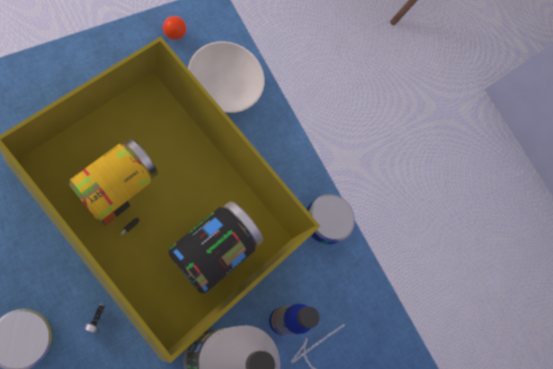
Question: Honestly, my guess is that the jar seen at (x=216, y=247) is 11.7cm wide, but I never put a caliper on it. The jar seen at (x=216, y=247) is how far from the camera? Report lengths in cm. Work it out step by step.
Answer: Physical span ≈ 8.2 cm
Edges: (198, 224), (235, 267)
Apparent span = √((235 - 198)² + (267 - 224)²) = 57 px
Focal length ≈ 570 px
Distance from the camera = focal length × physical span / apparent span = 570 × 8.2 / 57 = 82.0 cm
